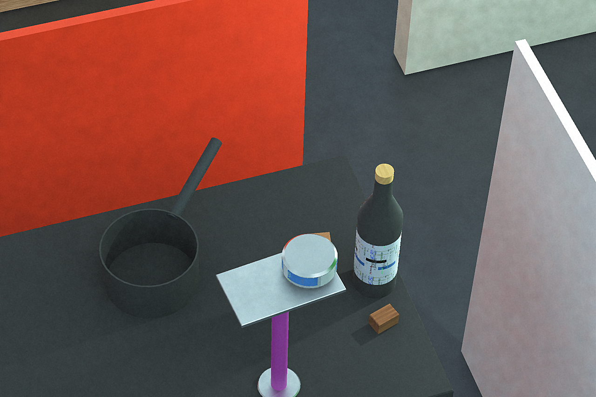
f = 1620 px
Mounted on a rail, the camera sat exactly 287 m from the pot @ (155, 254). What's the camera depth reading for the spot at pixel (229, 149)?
~334cm
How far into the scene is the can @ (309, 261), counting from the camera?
~246cm
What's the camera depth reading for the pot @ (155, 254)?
I think there's been a mix-up: it looks like 287cm, not 287 m.
